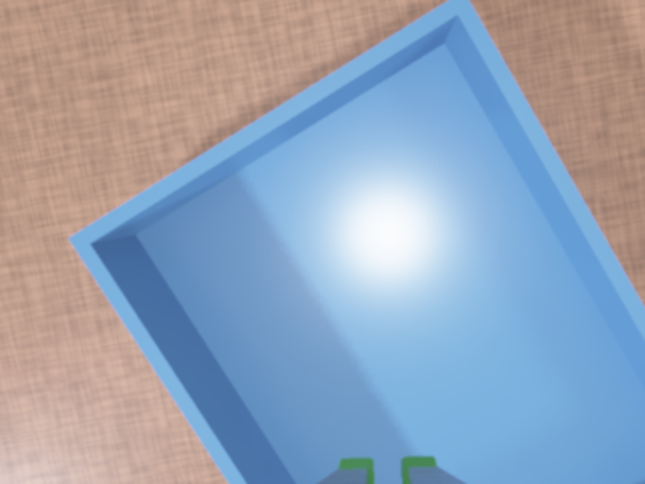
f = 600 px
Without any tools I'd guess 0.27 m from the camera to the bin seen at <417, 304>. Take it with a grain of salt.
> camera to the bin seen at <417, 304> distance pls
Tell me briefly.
I'd say 0.33 m.
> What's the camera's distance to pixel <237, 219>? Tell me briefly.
0.34 m from the camera.
